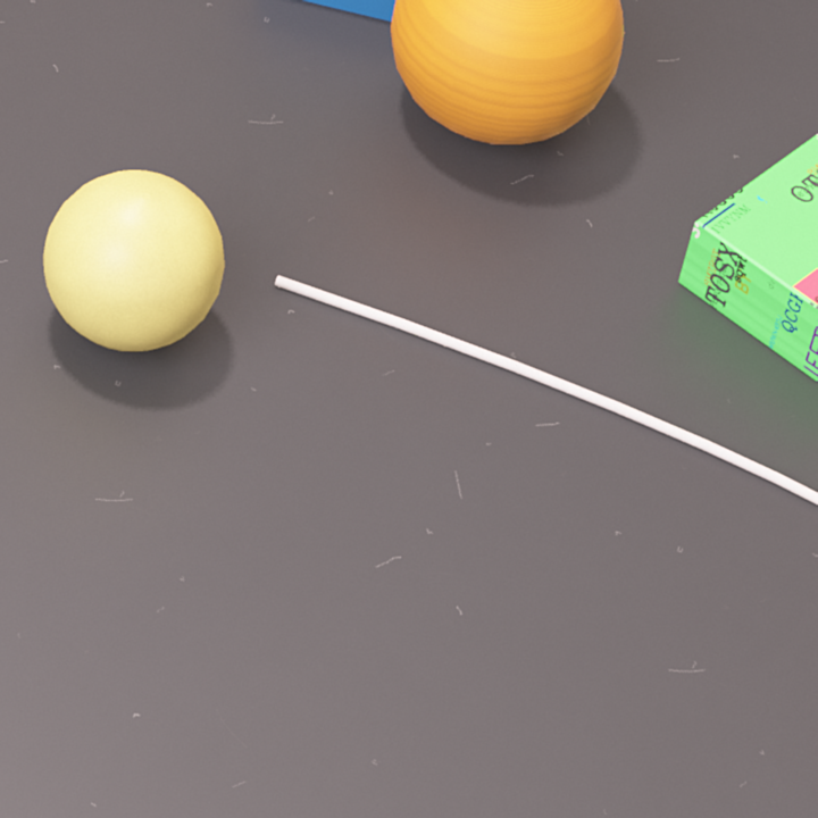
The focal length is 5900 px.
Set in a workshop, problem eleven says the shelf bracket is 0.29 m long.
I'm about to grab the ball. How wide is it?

~0.06 m

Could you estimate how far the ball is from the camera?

~1.82 m

